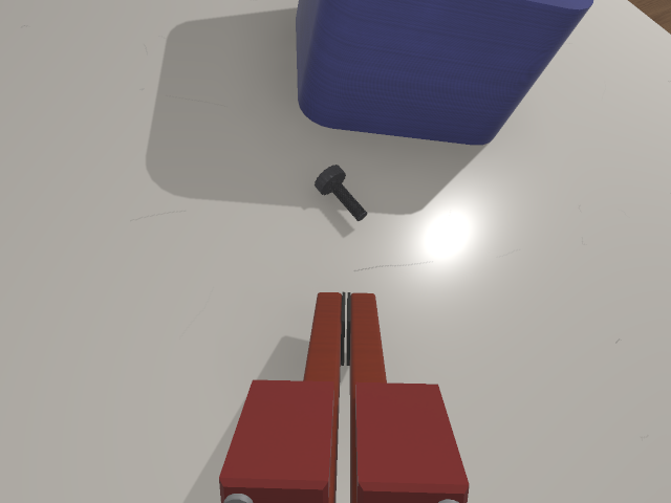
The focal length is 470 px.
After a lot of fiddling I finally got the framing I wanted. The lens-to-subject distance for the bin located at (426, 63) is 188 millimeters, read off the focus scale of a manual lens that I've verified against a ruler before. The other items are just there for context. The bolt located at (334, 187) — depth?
190 millimeters
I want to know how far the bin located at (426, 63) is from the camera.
188 millimeters
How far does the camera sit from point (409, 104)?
207 millimeters
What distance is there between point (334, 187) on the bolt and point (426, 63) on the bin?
62 millimeters
